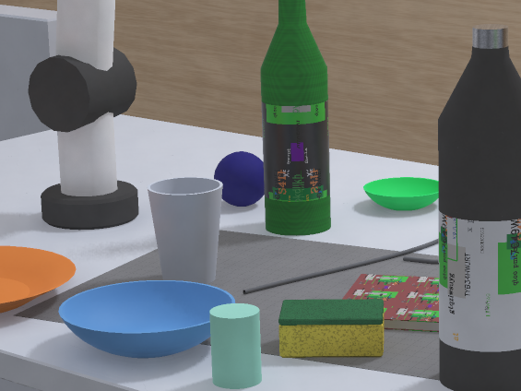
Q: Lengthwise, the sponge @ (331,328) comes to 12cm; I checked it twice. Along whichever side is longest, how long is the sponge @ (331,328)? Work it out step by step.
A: Actual size ~ 12.0 cm, as given
Answer: 12.0 cm
